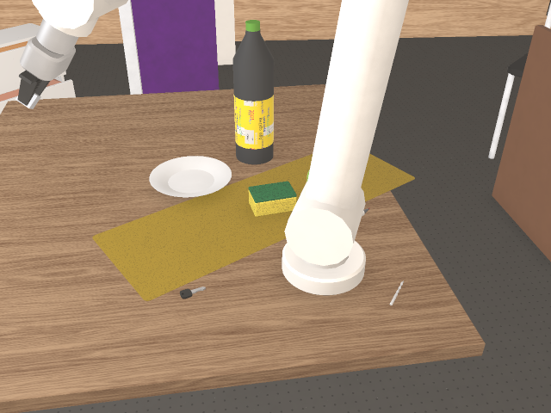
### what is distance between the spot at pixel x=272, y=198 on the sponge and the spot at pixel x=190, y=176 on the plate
Roughly 23 centimetres.

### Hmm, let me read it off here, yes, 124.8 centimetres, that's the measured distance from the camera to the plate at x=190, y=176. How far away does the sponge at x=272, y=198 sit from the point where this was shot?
Roughly 111.3 centimetres.

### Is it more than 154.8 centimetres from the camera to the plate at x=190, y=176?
No.

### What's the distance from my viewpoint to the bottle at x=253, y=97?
Roughly 121.4 centimetres.

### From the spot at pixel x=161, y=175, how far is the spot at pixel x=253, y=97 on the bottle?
Roughly 26.1 centimetres.

